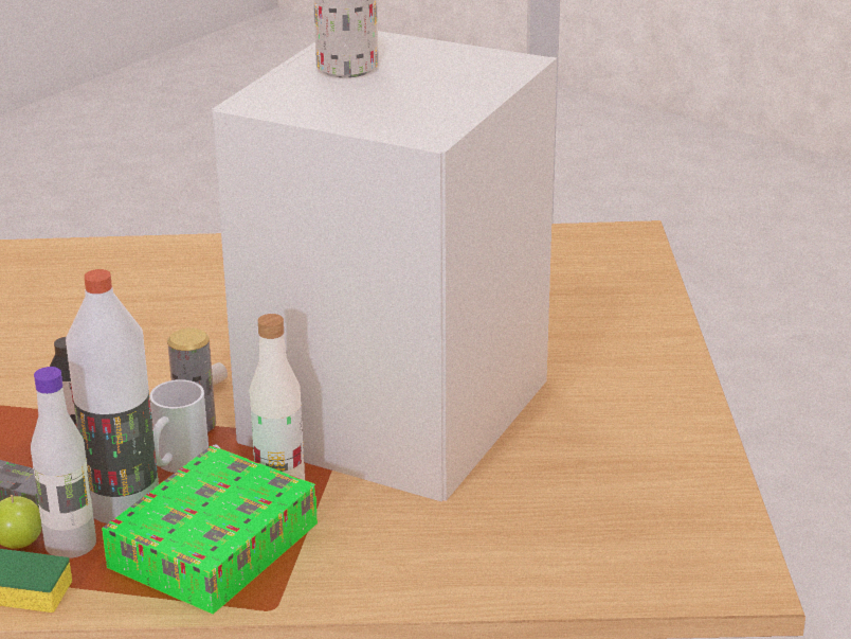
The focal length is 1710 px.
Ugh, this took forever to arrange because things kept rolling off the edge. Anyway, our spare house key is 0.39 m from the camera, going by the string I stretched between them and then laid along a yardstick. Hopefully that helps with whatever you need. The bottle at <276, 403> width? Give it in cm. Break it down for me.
Distance from the camera ≈ 199.7 cm
Opposite edges: (250, 398), (299, 396)
Apparent size = √((299 - 250)² + (398 - 396)²) = 49 px
Physical size = distance from the camera · apparent size / focal length = 199.7 · 49 / 1710 = 5.7 cm
